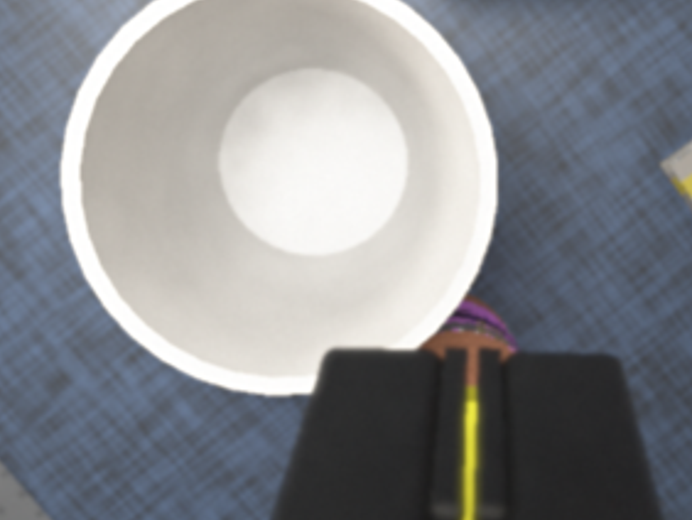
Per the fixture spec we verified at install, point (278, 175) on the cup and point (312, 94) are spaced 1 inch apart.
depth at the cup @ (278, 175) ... 12.3 inches
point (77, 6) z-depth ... 12.3 inches
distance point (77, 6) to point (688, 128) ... 7.1 inches
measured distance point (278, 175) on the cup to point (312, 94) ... 1 inch
